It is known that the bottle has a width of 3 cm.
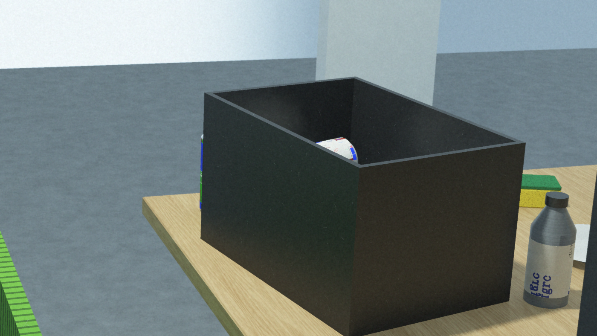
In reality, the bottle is 3 cm wide.
